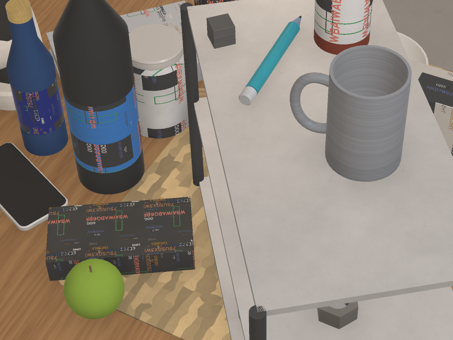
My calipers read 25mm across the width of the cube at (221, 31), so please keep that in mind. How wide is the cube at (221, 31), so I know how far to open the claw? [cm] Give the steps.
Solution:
Actual size = 2.5 cm (given)
So the width is 2.5 cm.
